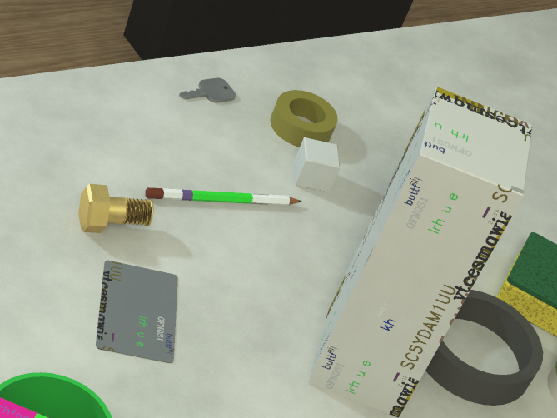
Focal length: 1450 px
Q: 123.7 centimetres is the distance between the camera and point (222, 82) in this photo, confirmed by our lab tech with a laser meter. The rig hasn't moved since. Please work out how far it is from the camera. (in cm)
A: 123.7
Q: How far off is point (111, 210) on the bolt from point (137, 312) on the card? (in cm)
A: 8.3
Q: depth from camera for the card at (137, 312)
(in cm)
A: 101.1
